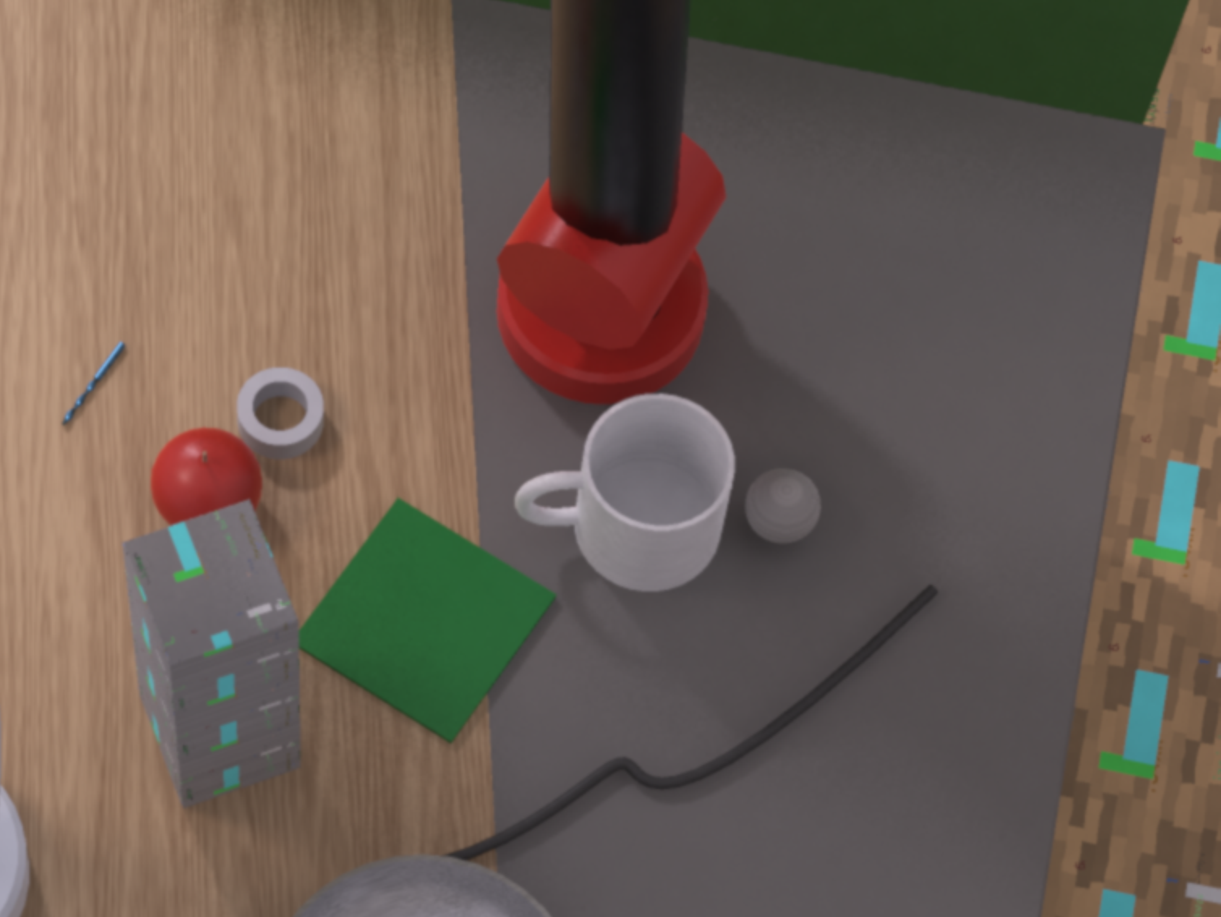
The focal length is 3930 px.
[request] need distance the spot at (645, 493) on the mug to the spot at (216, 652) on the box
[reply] 0.36m
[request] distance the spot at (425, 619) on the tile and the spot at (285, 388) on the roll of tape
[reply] 0.16m
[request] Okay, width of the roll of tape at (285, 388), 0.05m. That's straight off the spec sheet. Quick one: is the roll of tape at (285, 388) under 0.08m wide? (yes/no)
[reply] yes
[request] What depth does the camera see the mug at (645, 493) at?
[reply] 2.29m
